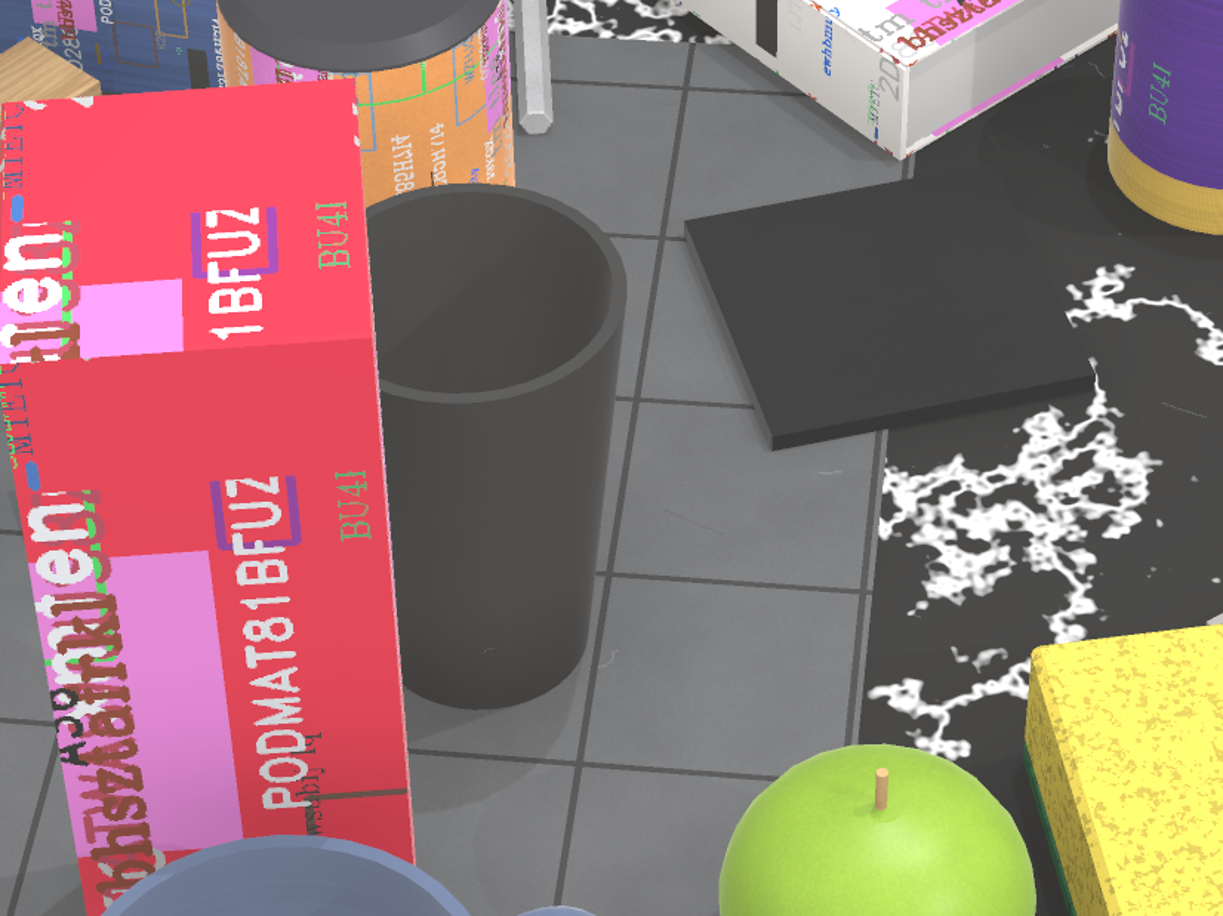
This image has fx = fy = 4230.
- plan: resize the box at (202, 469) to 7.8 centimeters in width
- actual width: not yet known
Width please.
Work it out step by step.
Distance from the camera ≈ 75.9 cm
Edges: (21, 517), (387, 489)
Apparent size = √((387 - 21)² + (517 - 489)²) = 367 px
Real size = distance from the camera · apparent size / focal length = 75.9 · 367 / 4230 = 6.6 cm
